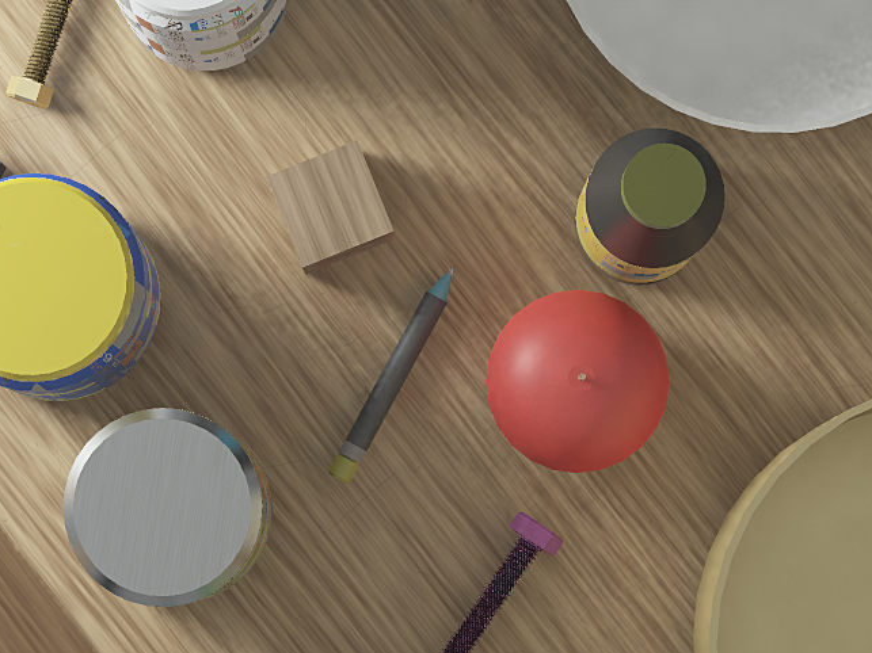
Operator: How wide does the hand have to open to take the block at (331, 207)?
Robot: ~0.04 m
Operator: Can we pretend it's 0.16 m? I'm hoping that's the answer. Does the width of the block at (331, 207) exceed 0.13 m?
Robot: nope
